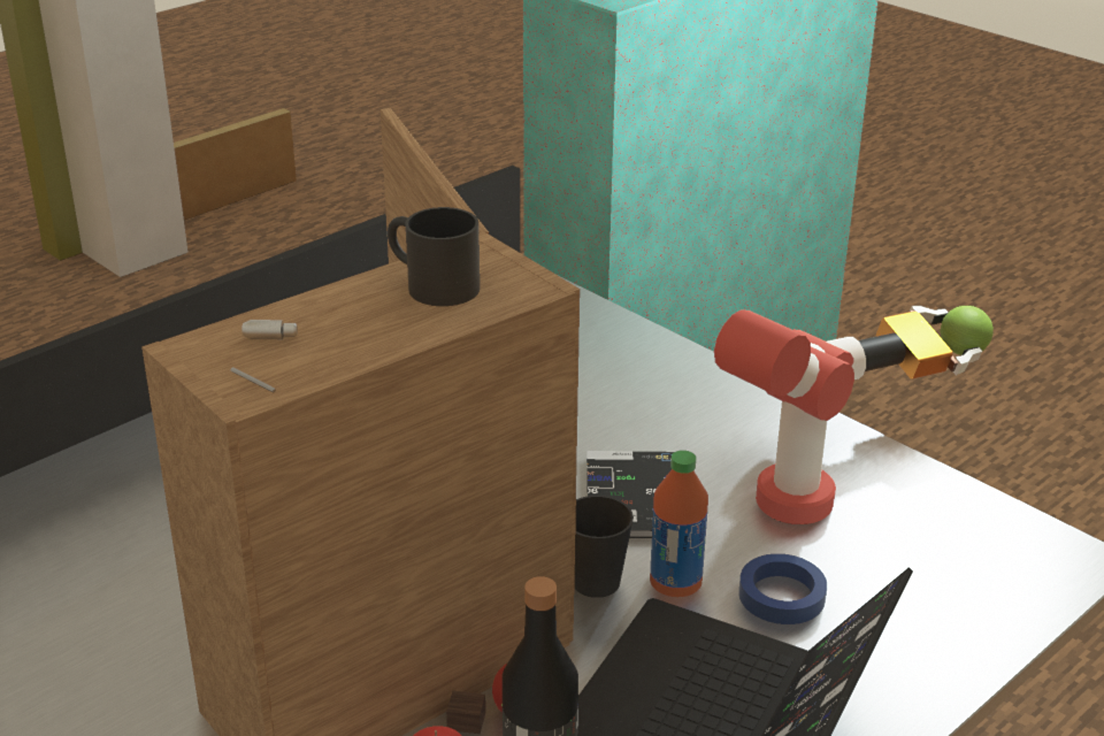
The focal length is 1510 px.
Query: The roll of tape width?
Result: 0.1 m
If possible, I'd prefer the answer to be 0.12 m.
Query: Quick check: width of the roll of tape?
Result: 0.1 m
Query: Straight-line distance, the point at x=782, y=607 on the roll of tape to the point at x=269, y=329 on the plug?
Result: 0.74 m
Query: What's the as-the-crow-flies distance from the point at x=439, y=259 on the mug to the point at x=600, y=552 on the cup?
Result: 0.5 m
